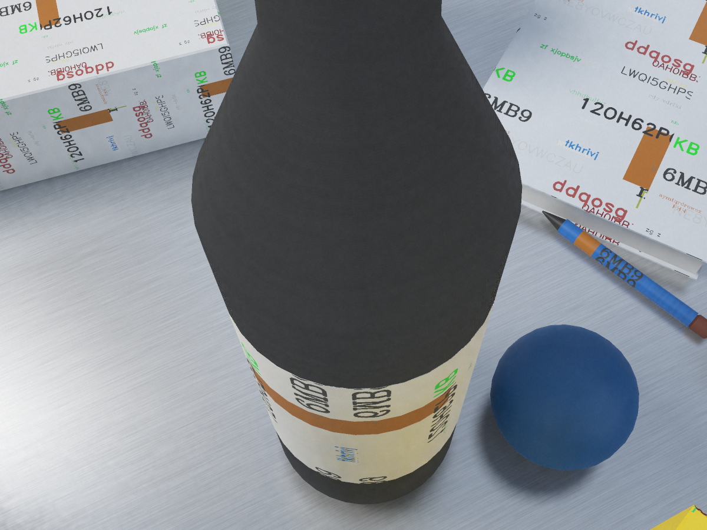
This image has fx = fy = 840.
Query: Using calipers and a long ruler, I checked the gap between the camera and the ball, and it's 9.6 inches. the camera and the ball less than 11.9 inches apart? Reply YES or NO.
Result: YES
